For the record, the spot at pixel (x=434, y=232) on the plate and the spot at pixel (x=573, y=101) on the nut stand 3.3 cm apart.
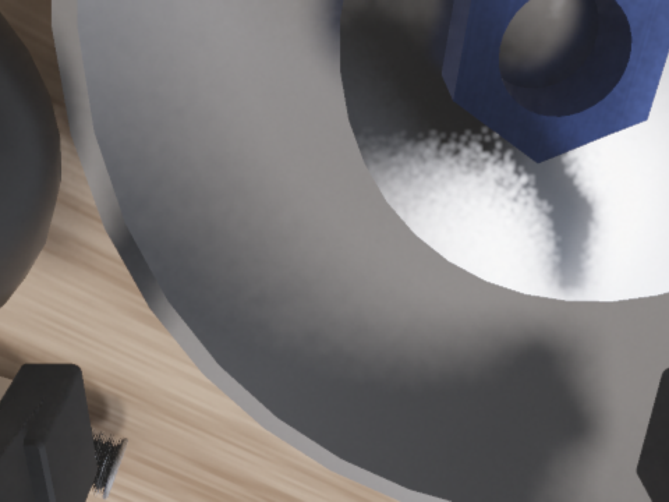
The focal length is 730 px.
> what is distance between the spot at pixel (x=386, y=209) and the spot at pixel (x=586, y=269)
Around 3.8 cm.
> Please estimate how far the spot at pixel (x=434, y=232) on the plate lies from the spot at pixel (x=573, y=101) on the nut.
3.3 cm.
